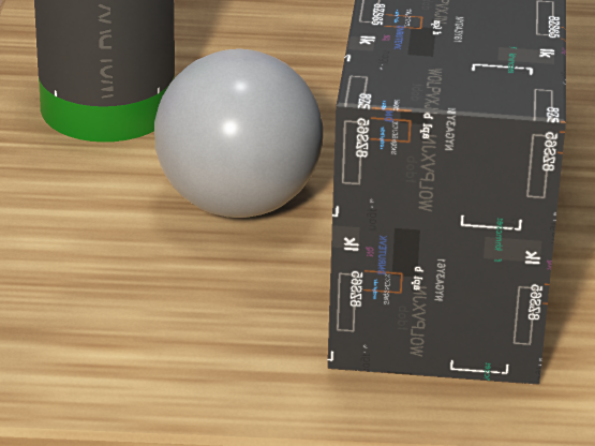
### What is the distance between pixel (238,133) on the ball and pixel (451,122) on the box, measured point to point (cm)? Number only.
10.6

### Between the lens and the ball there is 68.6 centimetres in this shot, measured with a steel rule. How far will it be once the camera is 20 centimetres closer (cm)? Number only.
48.6

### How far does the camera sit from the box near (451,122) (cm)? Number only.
60.5

